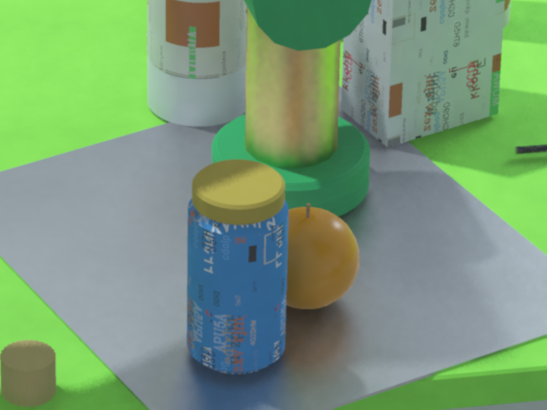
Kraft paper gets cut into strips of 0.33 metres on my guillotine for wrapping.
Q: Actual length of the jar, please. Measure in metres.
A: approximately 0.14 metres
